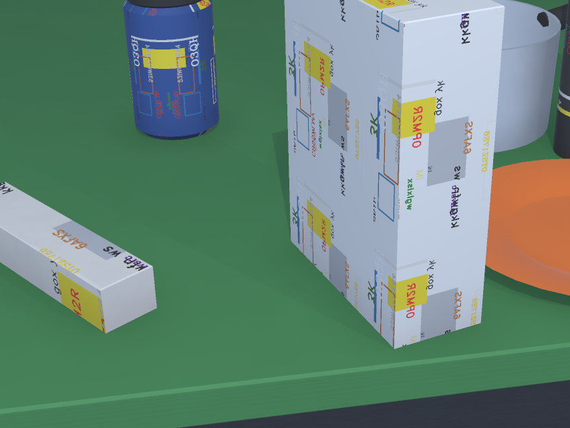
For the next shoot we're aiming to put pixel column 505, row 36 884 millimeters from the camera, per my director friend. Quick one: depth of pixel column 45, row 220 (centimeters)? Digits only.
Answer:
73.2
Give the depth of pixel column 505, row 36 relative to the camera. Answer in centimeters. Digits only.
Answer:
99.5
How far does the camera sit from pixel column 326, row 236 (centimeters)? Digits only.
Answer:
69.9
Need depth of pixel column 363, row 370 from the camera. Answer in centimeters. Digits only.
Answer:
62.3
